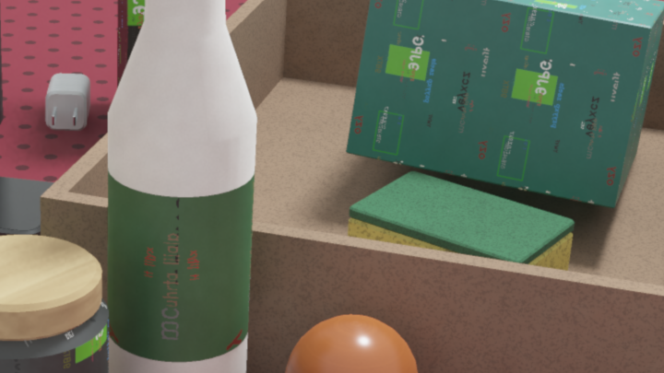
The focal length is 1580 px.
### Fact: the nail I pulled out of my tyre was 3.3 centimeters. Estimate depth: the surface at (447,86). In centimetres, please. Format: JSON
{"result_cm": 84.2}

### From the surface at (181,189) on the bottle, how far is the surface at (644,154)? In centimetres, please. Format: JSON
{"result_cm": 45.5}

